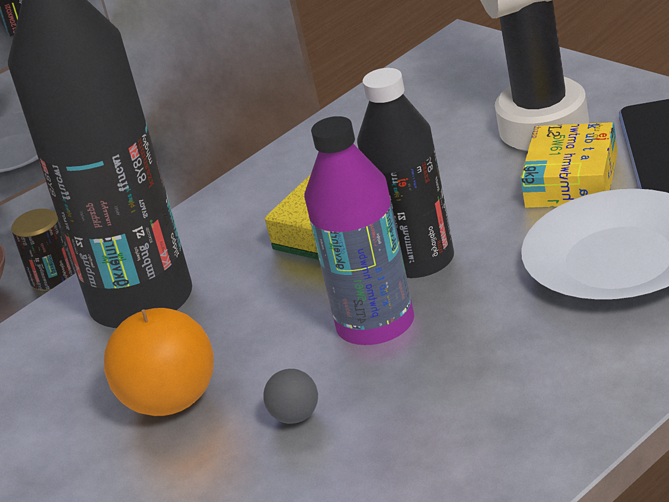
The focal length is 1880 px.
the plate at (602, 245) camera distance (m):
1.5
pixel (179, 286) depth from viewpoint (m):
1.5
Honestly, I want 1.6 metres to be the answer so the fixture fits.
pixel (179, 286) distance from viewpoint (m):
1.5
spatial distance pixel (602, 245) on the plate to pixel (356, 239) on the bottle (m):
0.2
